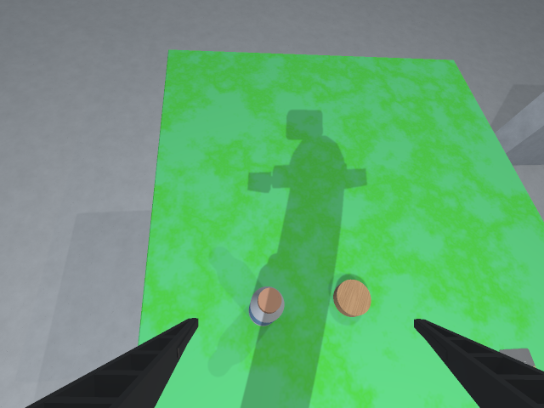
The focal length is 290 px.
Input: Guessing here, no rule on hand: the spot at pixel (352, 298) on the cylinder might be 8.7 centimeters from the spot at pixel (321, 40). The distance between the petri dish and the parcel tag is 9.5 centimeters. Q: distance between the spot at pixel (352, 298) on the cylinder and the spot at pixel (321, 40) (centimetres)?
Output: About 207.8 cm.
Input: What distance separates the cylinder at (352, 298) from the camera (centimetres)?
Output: Roughly 46.4 cm from the viewpoint.
